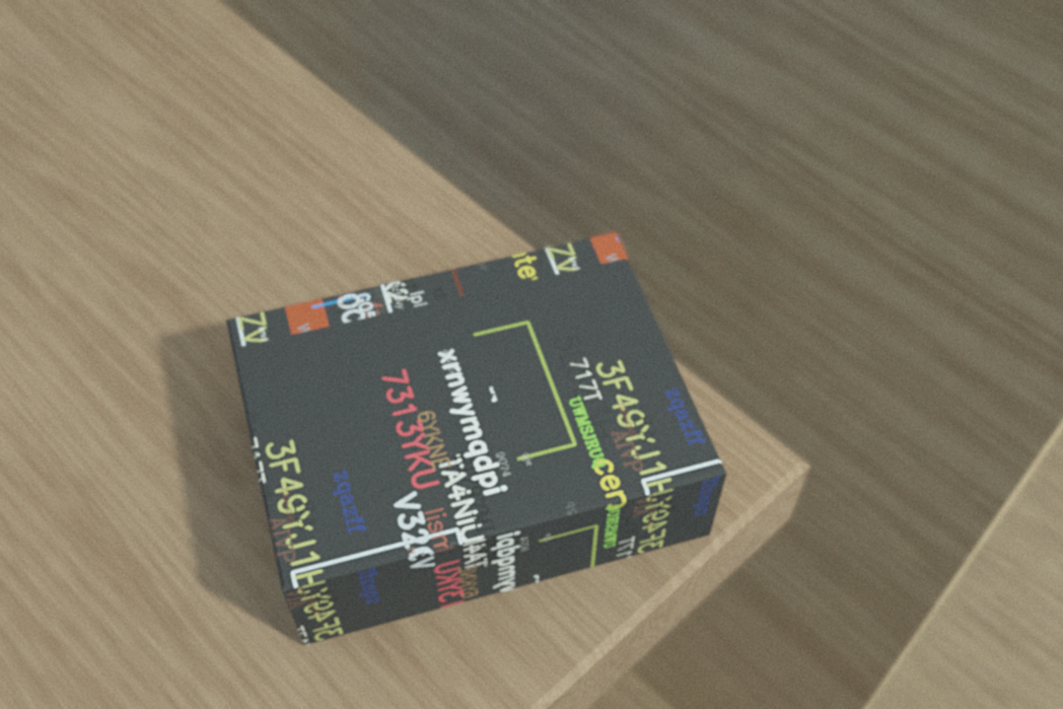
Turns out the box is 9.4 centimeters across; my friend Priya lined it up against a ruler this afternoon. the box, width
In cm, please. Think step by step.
Real size: about 9.4 cm (your figure)
No estimate is needed, so the answer is 9.4 cm.
